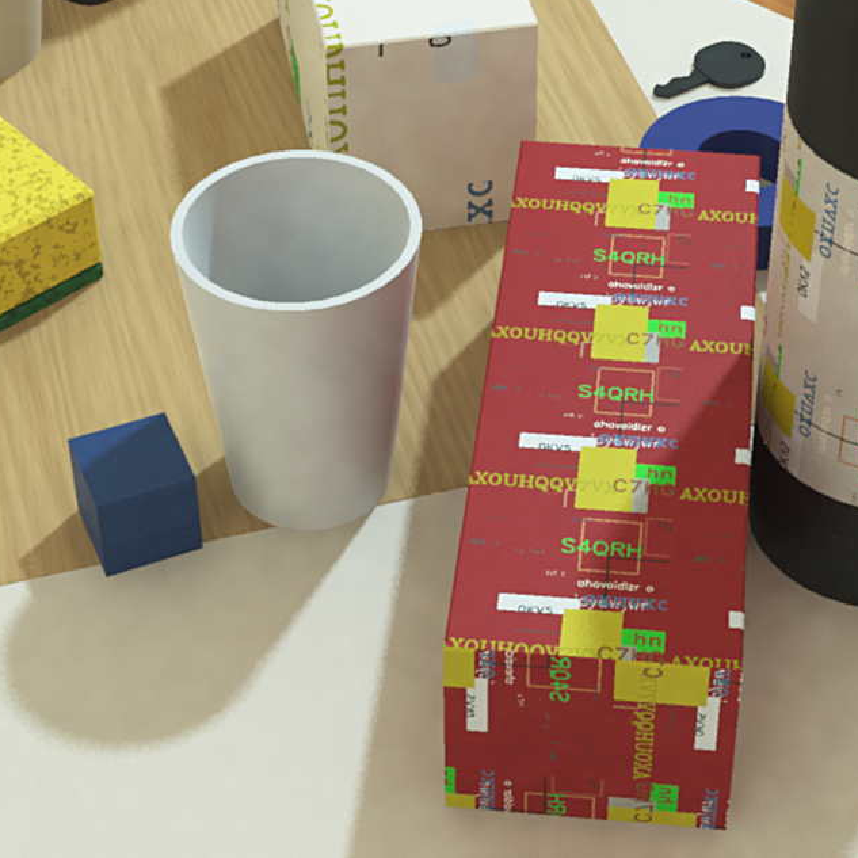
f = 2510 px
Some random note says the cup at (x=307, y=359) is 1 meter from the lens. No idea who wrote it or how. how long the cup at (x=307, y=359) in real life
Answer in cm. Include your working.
Distance from the camera ≈ 72.4 cm
Edges: (276, 152), (366, 511)
Size in the image = √((366 - 276)² + (511 - 152)²) = 370 px
Physical size = distance from the camera × size in the image / focal length = 72.4 × 370 / 2510 = 10.7 cm
